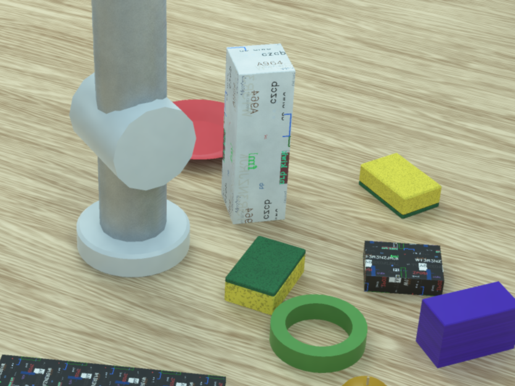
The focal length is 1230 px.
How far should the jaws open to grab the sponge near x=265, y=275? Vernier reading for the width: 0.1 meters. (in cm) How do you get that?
Actual span = 10.0 cm (given)
So the width is 10.0 cm.
